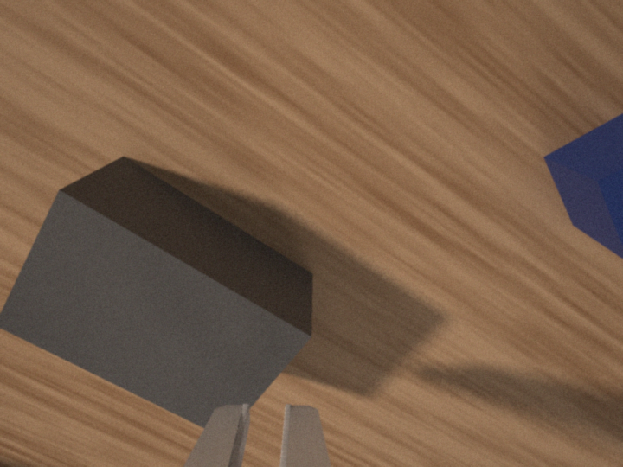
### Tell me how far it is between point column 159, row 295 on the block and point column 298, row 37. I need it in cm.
6.6 cm

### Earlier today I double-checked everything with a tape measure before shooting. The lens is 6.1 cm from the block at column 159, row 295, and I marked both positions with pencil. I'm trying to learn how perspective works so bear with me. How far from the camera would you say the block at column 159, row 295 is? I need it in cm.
6.1 cm

